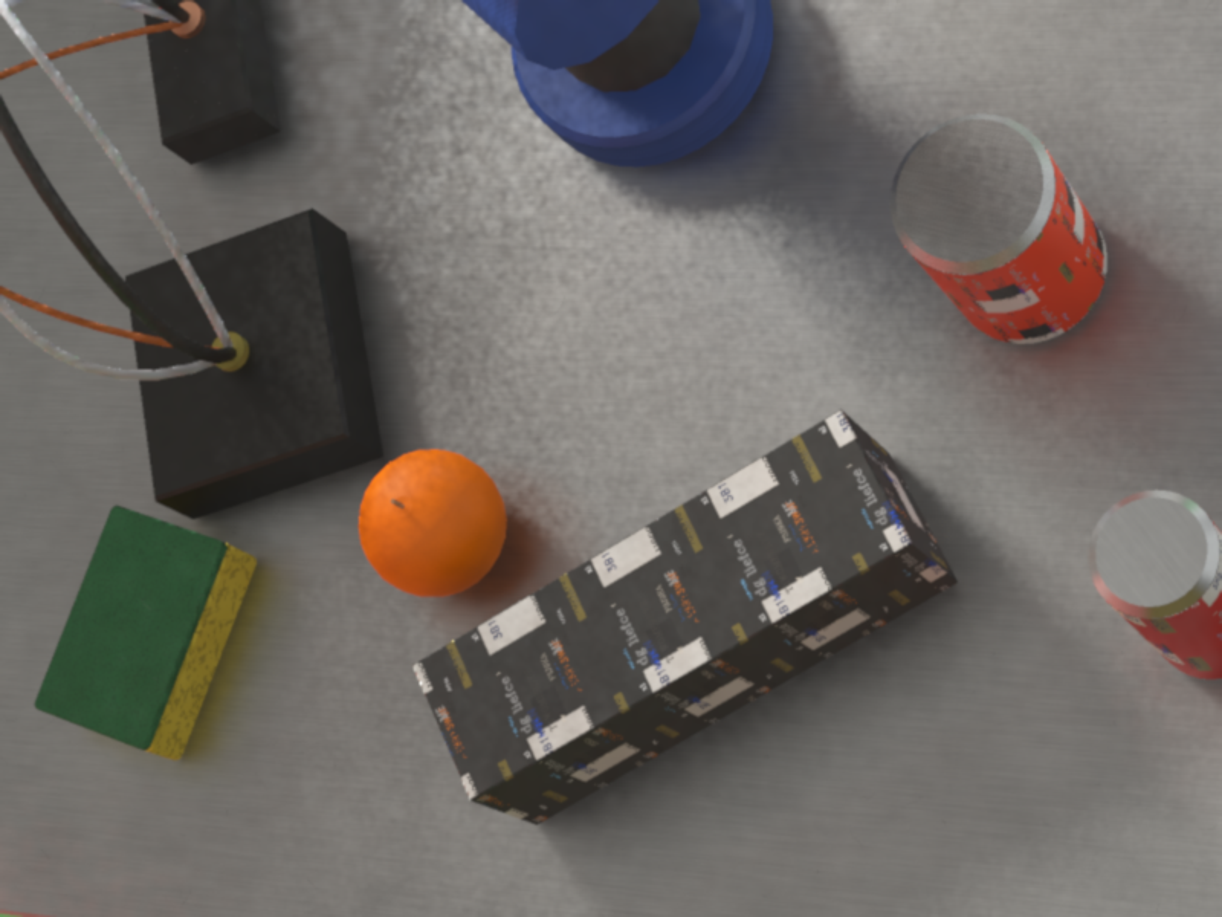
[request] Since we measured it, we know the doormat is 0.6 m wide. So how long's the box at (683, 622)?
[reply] The true length of the box at (683, 622), not its pixel size, is 0.24 m.
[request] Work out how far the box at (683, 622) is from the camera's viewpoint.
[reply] The distance from the camera to the box at (683, 622) is 1.26 m.
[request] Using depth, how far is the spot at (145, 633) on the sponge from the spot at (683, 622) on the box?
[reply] Measured point to point, the spot at (145, 633) on the sponge and the spot at (683, 622) on the box are 0.31 m apart.
